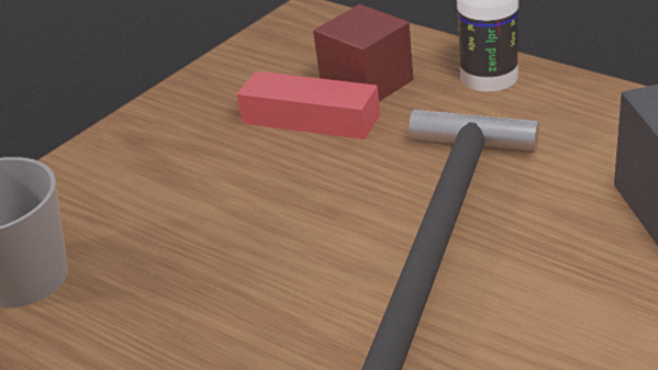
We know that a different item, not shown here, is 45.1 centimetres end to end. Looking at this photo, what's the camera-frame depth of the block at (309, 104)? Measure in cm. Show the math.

Real size ≈ 12.7 cm
Edges: (237, 96), (379, 113)
Size in pixels = √((379 − 237)² + (113 − 96)²) = 143 px
Focal length ≈ 990 px
Depth = focal length × real size ÷ size in pixels = 990 × 12.7 ÷ 143 = 87.9 cm
